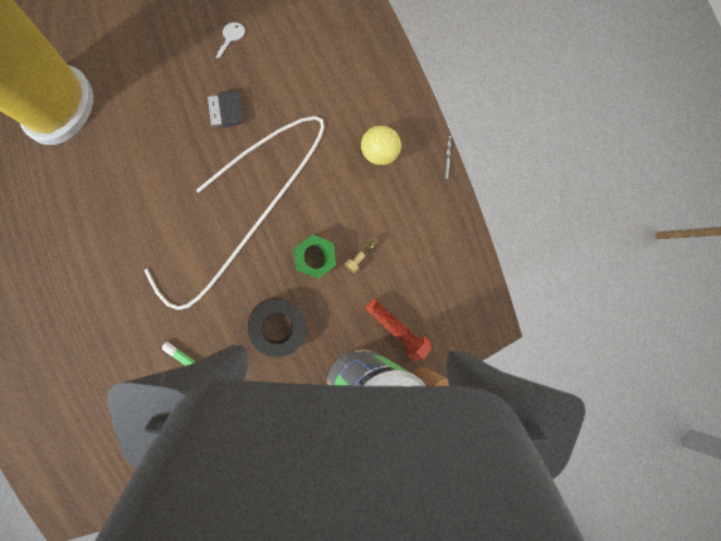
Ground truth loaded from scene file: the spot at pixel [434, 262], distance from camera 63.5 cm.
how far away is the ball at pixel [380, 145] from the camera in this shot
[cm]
55.3 cm
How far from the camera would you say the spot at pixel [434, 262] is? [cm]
63.5 cm
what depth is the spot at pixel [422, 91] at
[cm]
63.1 cm
